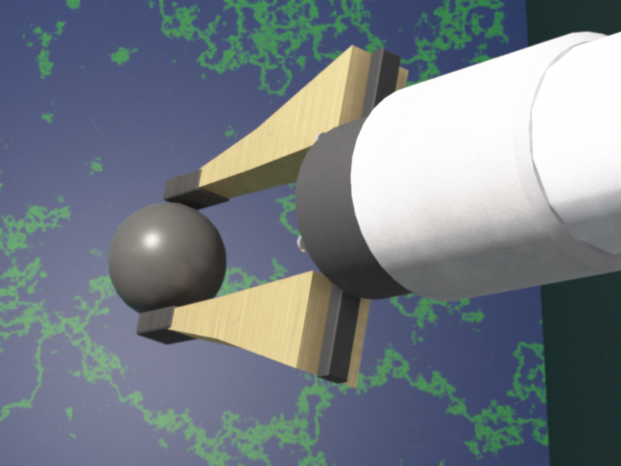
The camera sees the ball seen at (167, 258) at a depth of 688 millimeters.
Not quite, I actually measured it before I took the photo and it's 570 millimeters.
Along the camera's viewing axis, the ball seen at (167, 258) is 570 millimeters out.
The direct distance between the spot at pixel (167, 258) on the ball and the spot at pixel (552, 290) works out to 878 millimeters.
